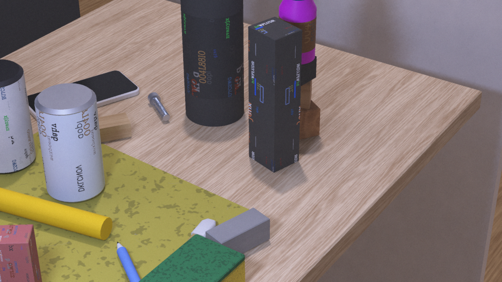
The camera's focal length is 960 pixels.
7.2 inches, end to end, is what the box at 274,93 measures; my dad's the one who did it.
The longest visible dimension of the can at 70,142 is 5.3 inches.
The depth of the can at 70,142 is 40.9 inches.
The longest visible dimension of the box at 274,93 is 7.2 inches.
